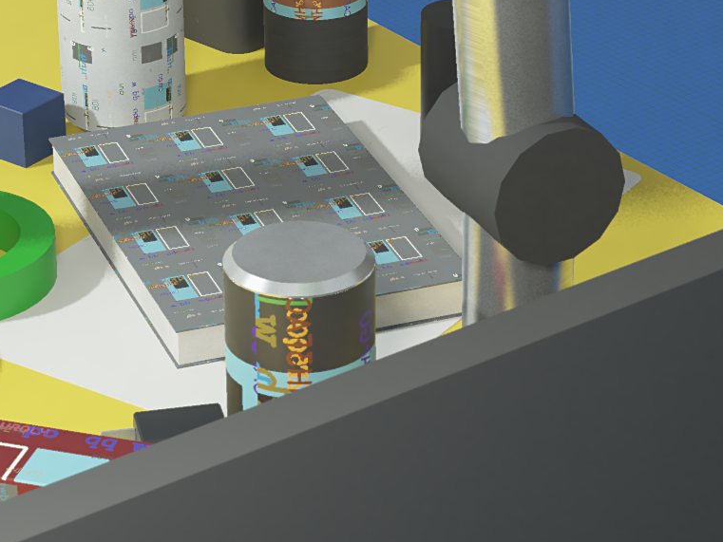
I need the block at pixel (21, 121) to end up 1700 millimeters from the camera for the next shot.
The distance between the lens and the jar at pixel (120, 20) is 1688 millimeters.
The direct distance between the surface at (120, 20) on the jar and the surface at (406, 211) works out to 204 millimeters.
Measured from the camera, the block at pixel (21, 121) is 1683 millimeters away.
